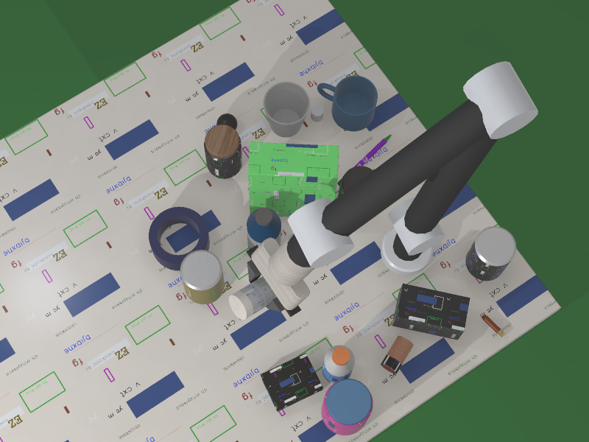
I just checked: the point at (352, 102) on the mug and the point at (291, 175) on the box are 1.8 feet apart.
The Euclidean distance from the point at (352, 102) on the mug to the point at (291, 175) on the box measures 1.8 feet.
